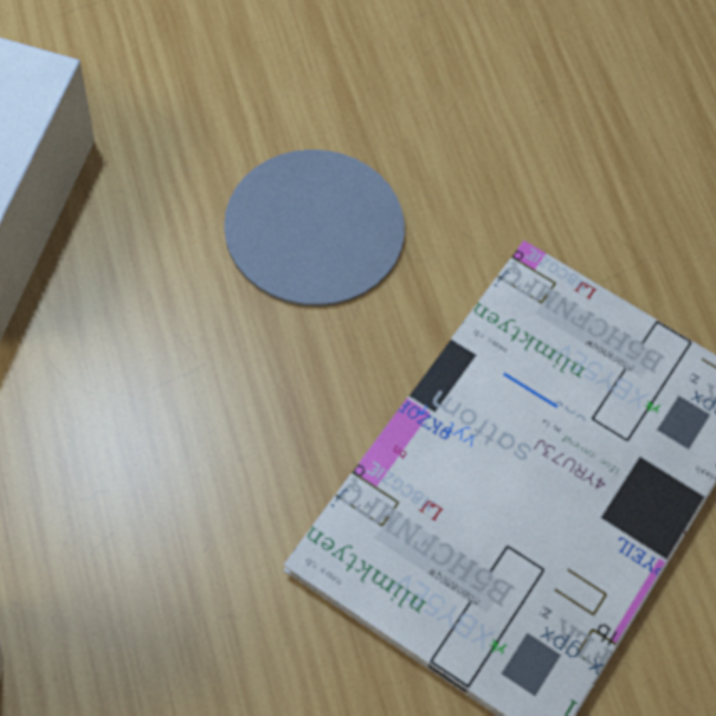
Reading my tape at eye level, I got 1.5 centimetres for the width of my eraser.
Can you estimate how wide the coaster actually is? about 9.5 centimetres
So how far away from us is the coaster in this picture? about 80.6 centimetres
